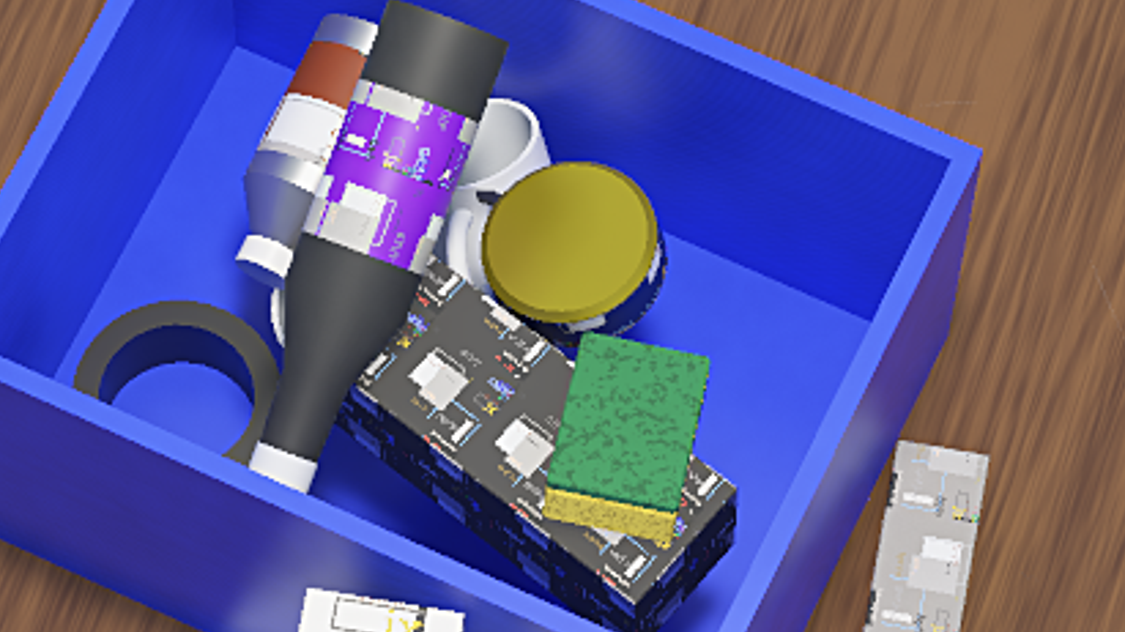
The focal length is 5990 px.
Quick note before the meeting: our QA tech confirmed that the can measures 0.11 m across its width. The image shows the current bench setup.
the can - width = 0.11 m
